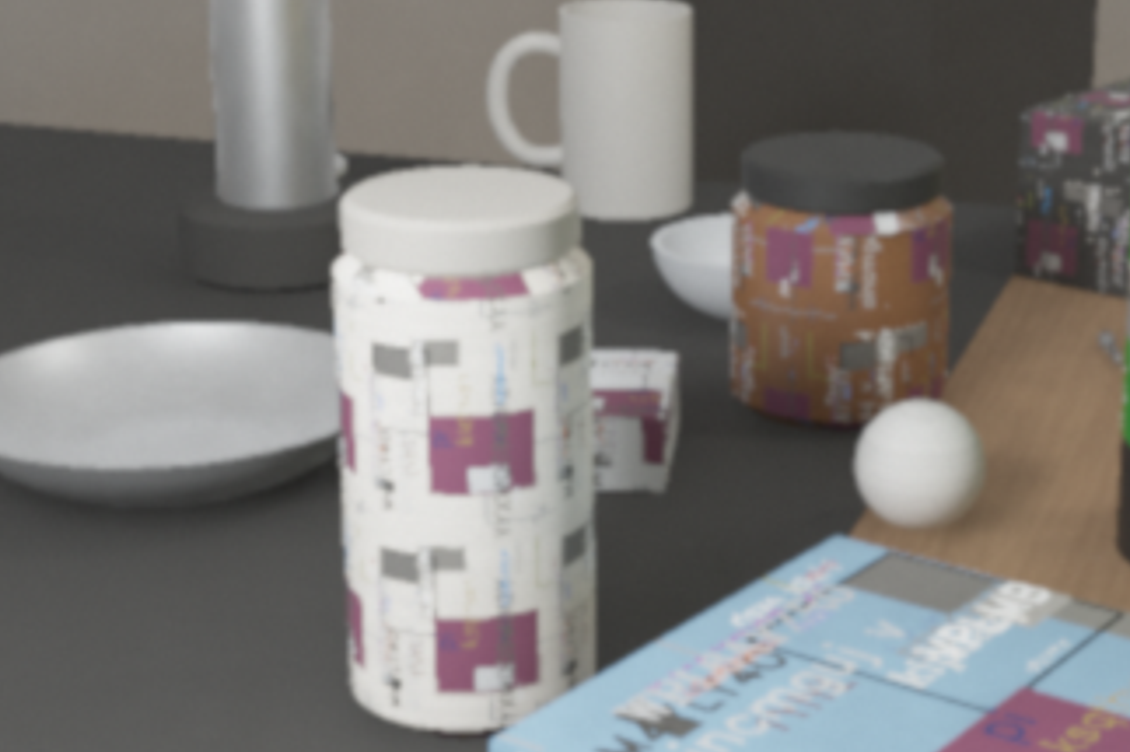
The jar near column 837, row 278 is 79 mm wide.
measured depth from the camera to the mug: 1180 mm
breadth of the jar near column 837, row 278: 79 mm
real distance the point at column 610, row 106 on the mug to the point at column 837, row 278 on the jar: 333 mm
